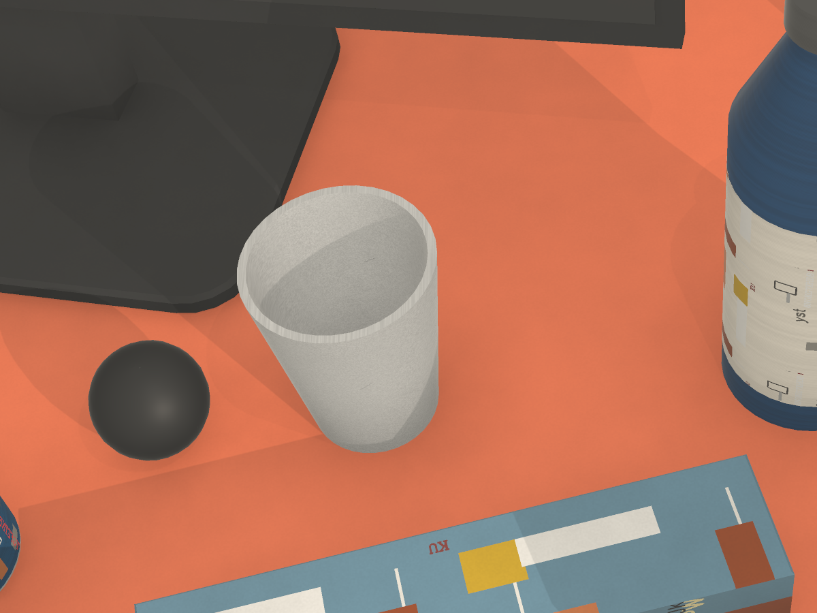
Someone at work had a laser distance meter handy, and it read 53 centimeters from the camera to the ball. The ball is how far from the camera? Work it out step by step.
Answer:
Depth ~ 53.0 cm (given)
No estimate is needed, so the answer is 53.0 cm.
